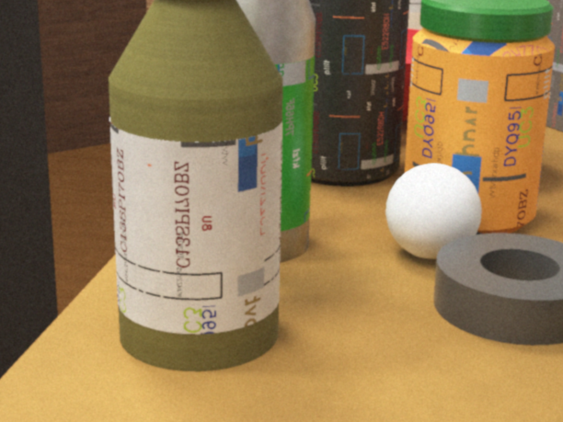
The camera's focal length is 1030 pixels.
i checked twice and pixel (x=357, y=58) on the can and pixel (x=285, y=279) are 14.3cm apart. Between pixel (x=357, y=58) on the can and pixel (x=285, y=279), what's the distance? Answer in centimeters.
14.3cm
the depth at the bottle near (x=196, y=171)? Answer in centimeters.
about 33.9cm
